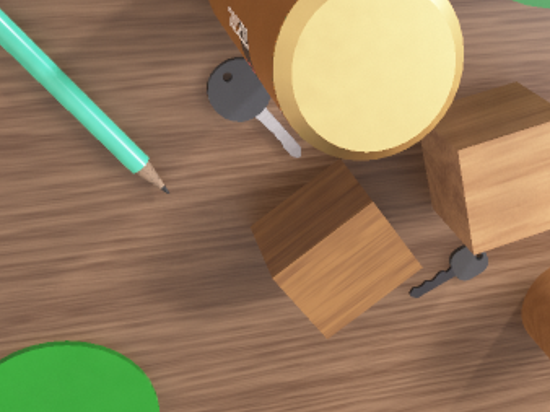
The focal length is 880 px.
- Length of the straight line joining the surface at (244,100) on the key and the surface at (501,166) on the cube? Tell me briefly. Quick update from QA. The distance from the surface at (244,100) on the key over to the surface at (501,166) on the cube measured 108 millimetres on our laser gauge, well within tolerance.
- It comes to 108 millimetres.
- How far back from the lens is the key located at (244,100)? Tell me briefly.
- Depth: 364 millimetres.
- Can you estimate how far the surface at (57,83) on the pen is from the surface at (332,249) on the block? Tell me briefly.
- It comes to 121 millimetres.
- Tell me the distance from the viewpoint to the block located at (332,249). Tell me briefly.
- The camera is 348 millimetres from the block located at (332,249).
